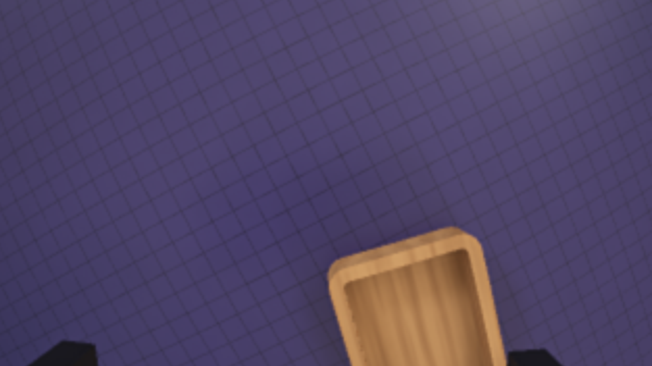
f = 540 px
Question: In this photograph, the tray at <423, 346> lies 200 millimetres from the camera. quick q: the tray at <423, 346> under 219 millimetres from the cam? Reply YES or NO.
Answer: YES

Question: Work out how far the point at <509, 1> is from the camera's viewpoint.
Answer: About 194 millimetres

